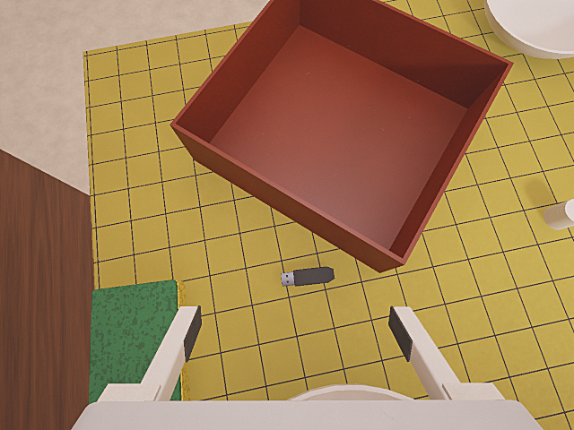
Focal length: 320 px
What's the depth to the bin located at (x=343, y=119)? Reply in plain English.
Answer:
The distance from the camera to the bin located at (x=343, y=119) is 35.1 cm.
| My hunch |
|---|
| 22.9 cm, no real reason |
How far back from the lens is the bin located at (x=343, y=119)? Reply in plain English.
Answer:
The distance from the camera to the bin located at (x=343, y=119) is 35.1 cm.
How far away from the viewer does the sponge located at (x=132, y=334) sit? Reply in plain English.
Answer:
The sponge located at (x=132, y=334) is at a depth of 27.3 cm.
